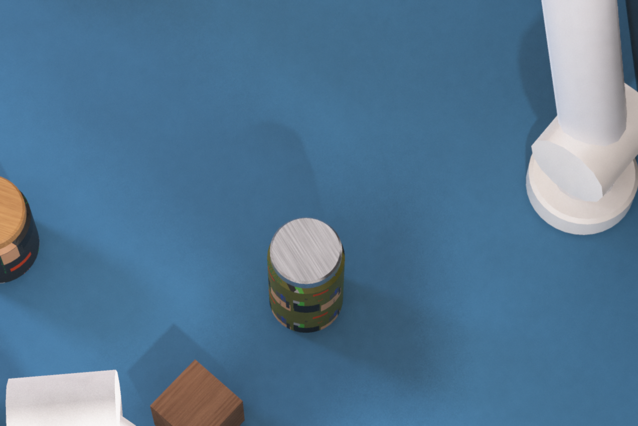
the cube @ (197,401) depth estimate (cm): 187
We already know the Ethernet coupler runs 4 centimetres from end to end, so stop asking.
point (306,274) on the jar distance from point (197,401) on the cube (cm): 16
